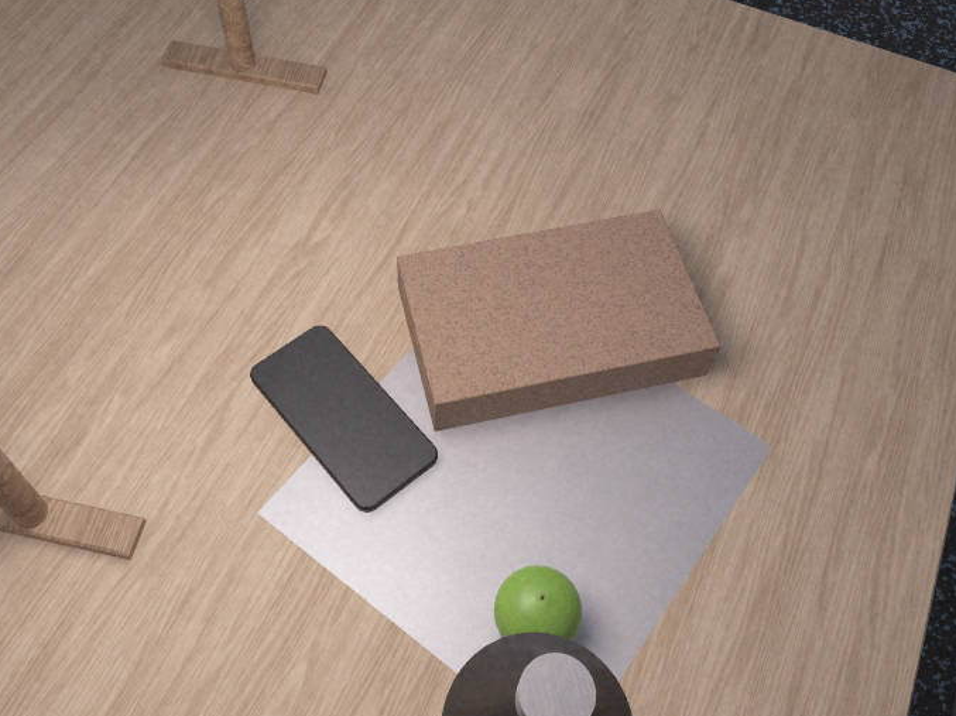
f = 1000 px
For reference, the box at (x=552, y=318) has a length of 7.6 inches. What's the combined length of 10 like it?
76 inches
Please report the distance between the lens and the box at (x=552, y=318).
Approx. 25.7 inches
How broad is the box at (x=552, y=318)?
Approx. 4.8 inches
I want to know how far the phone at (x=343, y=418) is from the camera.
Approx. 25.4 inches
